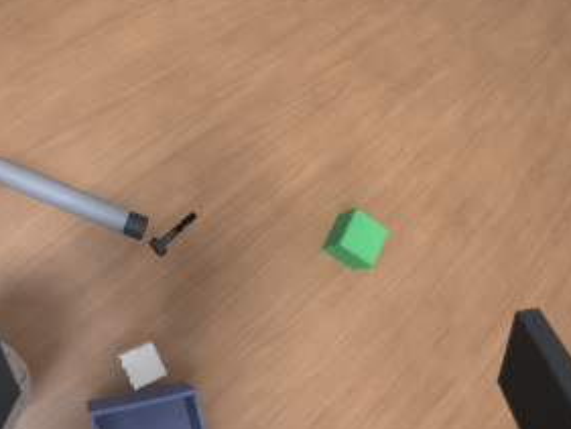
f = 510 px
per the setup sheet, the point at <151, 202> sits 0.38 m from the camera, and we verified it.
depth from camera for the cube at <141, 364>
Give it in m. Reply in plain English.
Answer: The cube at <141, 364> has a depth from the camera of 0.33 m.
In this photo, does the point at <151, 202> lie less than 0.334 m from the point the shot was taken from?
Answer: no
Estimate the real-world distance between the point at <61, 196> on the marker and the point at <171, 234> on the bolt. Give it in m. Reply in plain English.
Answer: The segment joining the point at <61, 196> on the marker and the point at <171, 234> on the bolt has a length of 0.086 m.
